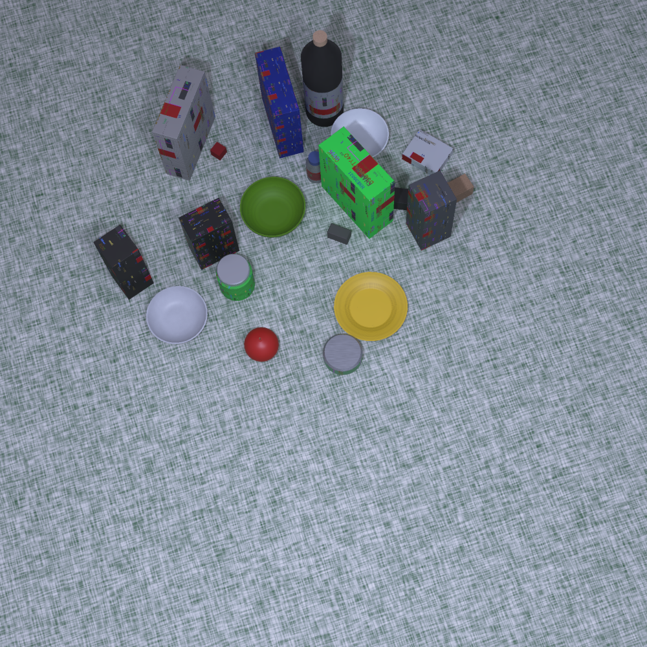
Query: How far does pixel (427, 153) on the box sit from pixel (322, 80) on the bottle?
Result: 30 centimeters.
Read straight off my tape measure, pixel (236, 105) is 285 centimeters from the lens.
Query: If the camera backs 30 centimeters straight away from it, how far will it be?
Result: 315 centimeters.
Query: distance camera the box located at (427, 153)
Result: 276 centimeters.
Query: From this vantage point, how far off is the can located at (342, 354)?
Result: 261 centimeters.
